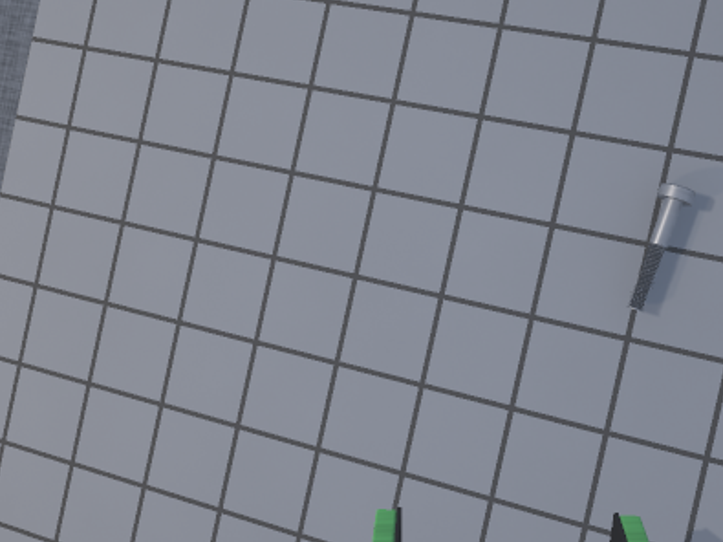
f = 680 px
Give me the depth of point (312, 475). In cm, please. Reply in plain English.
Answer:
Somewhere near 16.9 centimeters.
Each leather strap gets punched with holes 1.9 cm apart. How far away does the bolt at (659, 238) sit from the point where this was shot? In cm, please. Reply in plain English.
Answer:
Its depth is about 14.2 centimeters.
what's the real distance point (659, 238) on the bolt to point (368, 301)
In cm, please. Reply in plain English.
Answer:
approx 6.8 centimeters
